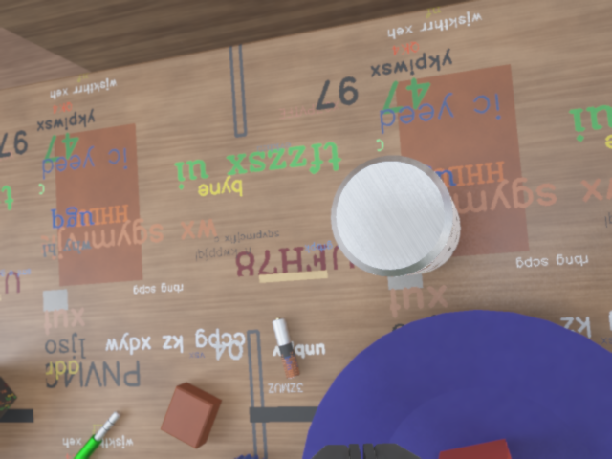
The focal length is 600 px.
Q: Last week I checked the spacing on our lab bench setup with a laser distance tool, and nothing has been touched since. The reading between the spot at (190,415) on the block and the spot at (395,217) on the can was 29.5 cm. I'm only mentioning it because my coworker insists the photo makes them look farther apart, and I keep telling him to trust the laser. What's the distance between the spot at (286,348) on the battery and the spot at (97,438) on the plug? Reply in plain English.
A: The spot at (286,348) on the battery and the spot at (97,438) on the plug are 22 cm apart.
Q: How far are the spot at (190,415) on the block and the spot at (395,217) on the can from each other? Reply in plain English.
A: The straight-line distance between the spot at (190,415) on the block and the spot at (395,217) on the can is 29.5 cm.
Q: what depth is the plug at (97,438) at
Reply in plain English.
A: The plug at (97,438) sits 59.4 cm from the camera.
